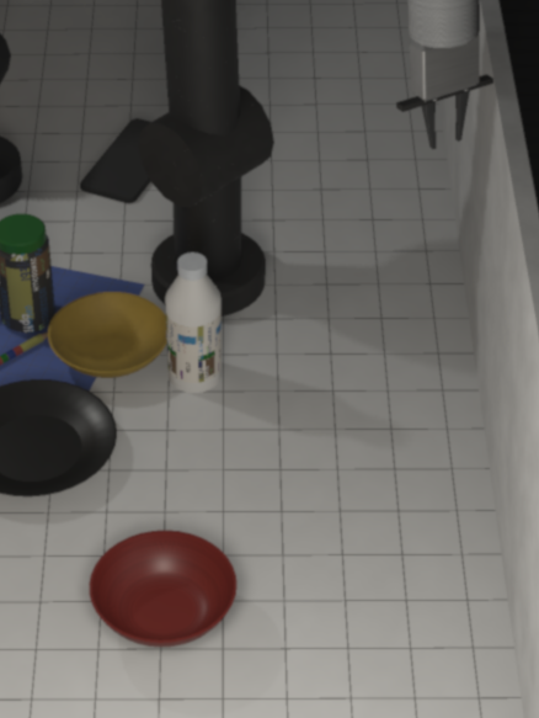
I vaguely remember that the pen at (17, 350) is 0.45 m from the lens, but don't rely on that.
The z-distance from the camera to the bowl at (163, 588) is 1.91 m.
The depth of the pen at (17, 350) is 2.15 m.
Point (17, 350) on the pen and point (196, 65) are 0.38 m apart.
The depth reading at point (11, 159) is 2.37 m.
